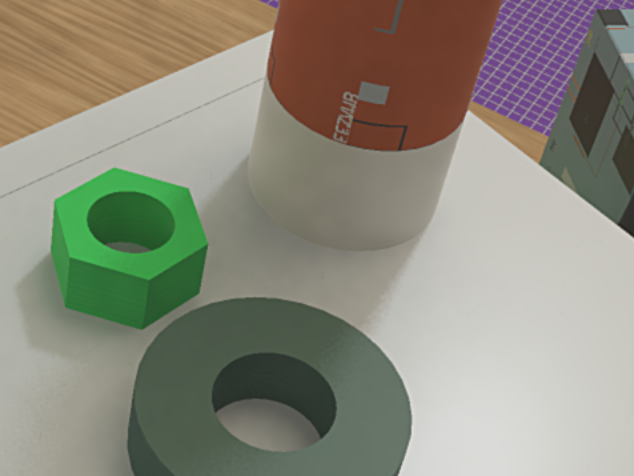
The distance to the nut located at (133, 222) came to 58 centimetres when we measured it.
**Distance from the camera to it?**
58 centimetres

